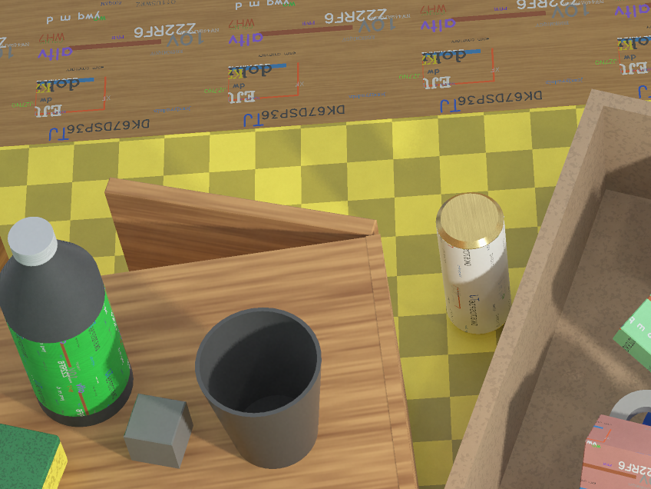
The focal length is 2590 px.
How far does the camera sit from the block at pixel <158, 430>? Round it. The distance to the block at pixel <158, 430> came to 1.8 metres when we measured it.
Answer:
From what you told me, 1.8 metres.
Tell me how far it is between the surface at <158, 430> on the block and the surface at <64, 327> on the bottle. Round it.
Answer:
0.1 metres
